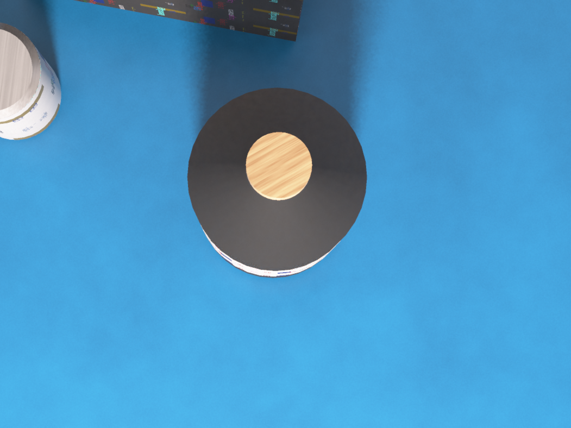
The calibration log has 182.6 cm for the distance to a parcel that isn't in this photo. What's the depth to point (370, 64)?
It's roughly 131.1 cm from the lens.
